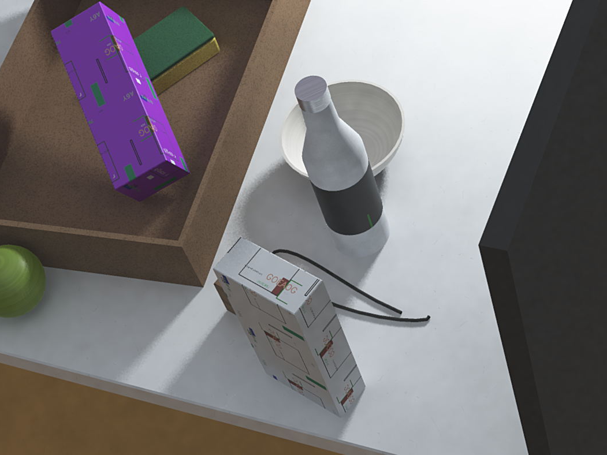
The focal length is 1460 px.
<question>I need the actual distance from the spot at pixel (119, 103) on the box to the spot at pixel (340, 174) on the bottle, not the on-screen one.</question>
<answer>0.3 m</answer>
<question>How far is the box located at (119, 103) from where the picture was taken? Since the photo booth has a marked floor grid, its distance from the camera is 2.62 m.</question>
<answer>2.62 m</answer>
